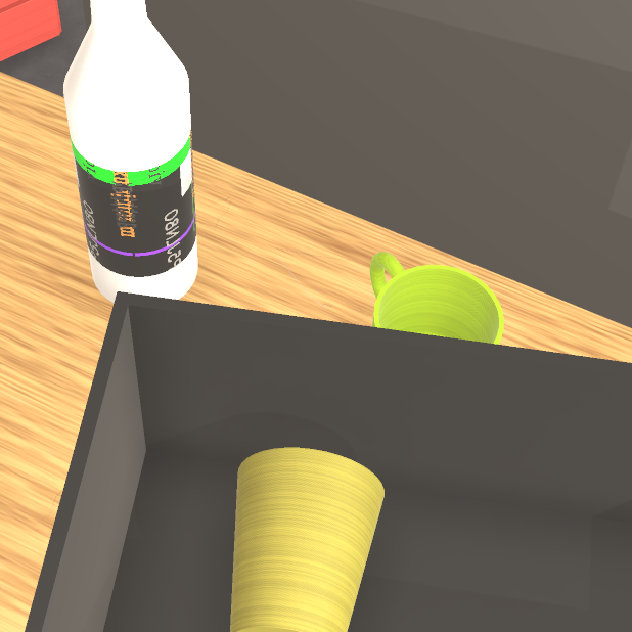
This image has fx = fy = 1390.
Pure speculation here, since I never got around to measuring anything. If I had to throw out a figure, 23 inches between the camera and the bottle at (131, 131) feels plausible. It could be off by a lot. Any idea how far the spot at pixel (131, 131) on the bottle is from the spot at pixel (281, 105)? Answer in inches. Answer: Just about 19.3 inches.
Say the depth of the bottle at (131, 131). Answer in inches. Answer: Approximately 31.9 inches.
